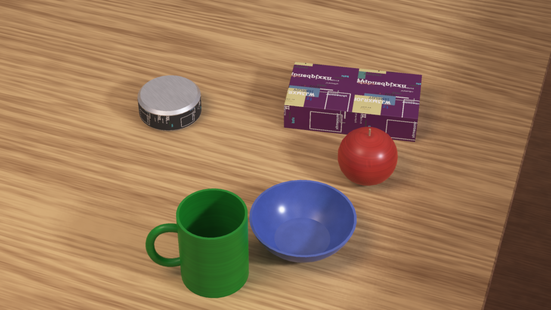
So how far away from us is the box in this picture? about 134.4 cm
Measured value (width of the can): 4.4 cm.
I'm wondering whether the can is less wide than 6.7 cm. yes
